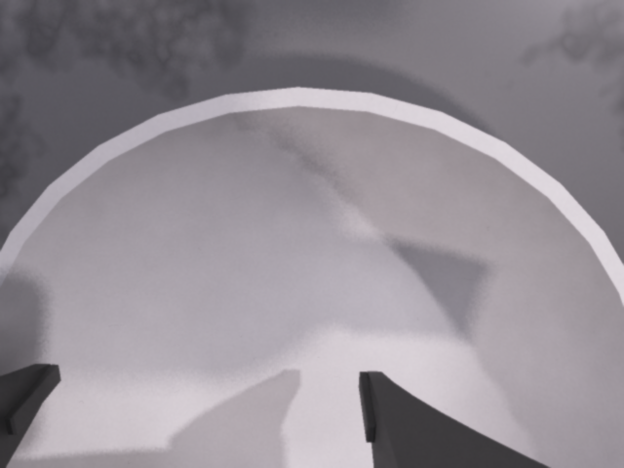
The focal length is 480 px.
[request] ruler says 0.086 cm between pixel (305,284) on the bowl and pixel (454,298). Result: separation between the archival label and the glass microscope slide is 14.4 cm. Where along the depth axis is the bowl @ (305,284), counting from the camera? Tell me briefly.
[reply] Estimated at 12.7 cm.
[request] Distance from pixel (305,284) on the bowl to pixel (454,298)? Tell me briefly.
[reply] 0.086 cm can't be right. It looks like about 3.9 cm.
